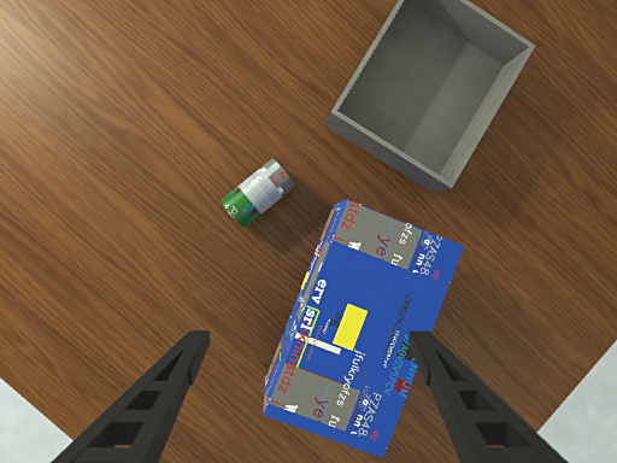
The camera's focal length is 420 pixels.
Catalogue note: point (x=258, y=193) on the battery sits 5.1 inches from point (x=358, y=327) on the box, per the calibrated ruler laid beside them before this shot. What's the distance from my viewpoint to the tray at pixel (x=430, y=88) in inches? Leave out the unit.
14.7

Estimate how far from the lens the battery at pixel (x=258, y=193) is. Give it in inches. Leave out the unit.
13.2

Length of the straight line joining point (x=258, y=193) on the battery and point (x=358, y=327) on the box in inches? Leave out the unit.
5.1

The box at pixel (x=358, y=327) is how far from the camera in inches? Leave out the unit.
11.6

